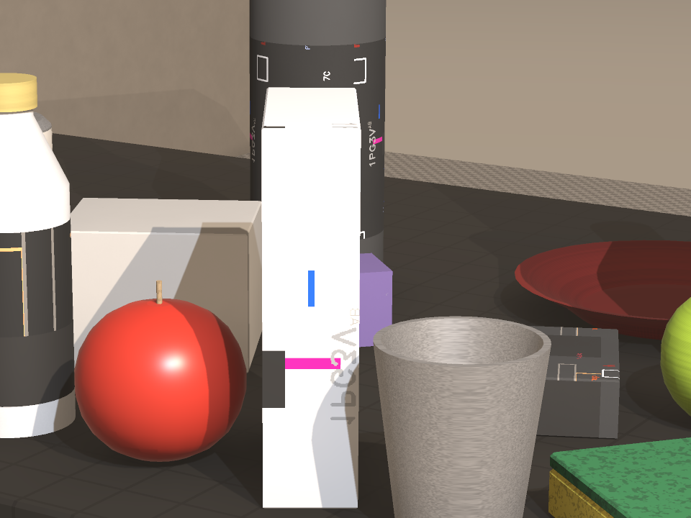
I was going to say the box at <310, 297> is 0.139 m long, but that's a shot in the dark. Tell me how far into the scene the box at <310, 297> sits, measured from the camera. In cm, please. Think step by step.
True size ≈ 18.4 cm
Endpoints: (310, 88), (310, 508)
Size in pixels = 508 - 88 = 420 px
Focal length ≈ 2110 px
Depth = focal length · true size / size in pixels = 2110 · 18.4 / 420 = 92.4 cm
